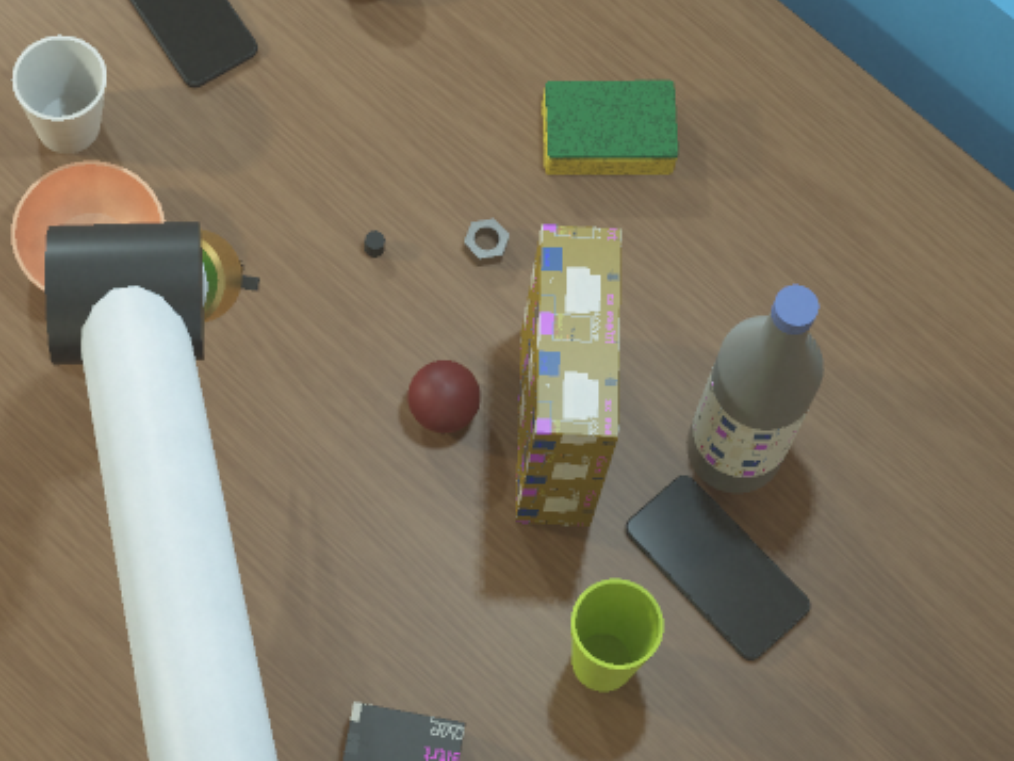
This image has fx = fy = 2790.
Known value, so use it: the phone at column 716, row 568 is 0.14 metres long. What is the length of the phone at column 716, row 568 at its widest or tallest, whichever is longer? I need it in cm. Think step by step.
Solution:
Real size = 14.0 cm (from the question)
Answer: 14.0 cm
